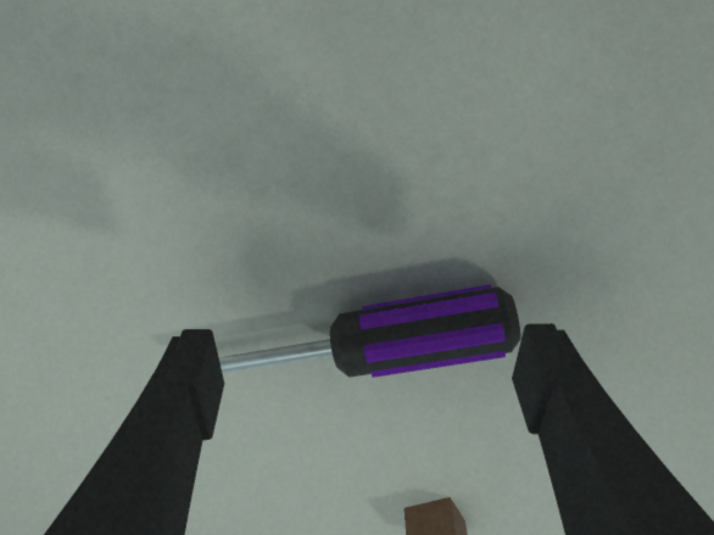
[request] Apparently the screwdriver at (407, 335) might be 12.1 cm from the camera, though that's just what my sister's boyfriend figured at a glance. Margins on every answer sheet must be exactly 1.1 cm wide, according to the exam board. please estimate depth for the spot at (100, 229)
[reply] 15.4 cm
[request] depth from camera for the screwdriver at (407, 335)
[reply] 15.4 cm
